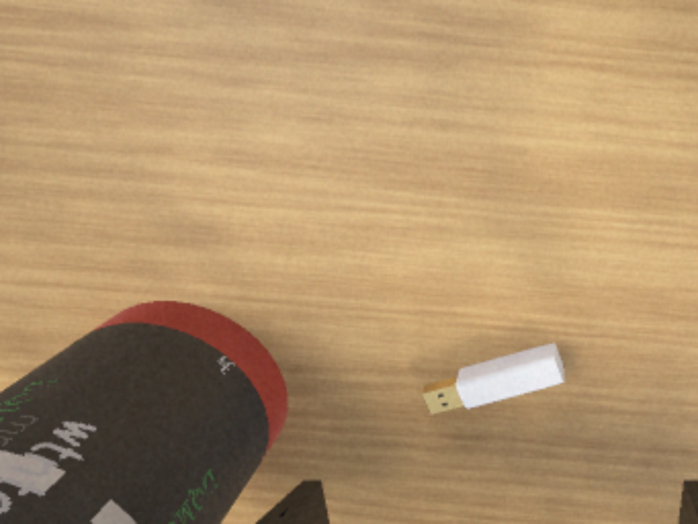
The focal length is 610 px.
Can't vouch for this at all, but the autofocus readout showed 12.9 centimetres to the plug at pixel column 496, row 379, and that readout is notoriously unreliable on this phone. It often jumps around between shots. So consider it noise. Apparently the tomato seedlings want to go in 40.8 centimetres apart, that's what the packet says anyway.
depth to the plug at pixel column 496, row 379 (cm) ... 17.9
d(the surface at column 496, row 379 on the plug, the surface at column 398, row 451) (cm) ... 5.3
